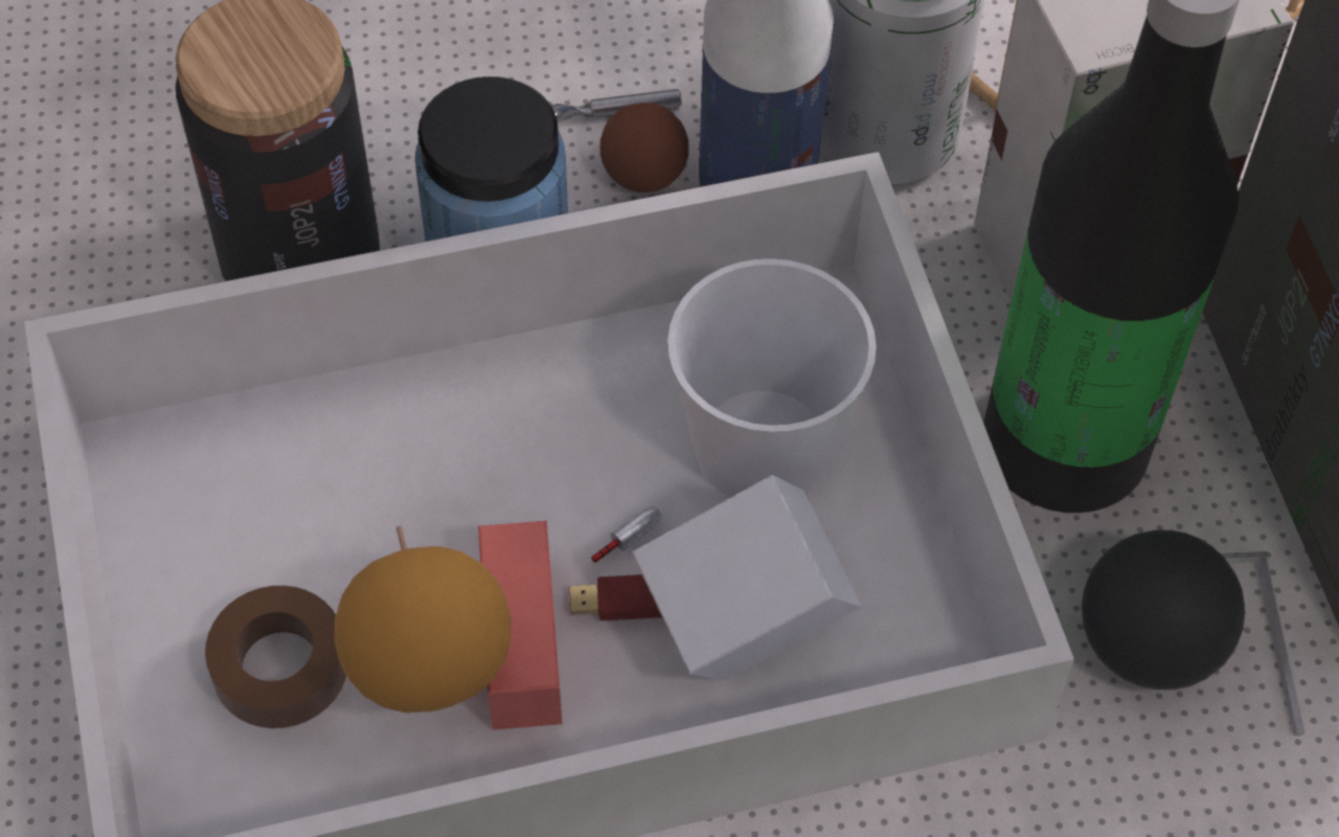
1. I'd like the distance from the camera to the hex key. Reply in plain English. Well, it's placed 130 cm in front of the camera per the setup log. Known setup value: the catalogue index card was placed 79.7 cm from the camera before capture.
Measured from the camera, the hex key is 130 cm away.
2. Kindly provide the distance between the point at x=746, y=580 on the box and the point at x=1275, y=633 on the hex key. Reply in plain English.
Measured point to point, the point at x=746, y=580 on the box and the point at x=1275, y=633 on the hex key are 30.8 cm apart.
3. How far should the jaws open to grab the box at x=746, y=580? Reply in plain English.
The span of the box at x=746, y=580 from edge to edge is 9.8 cm.
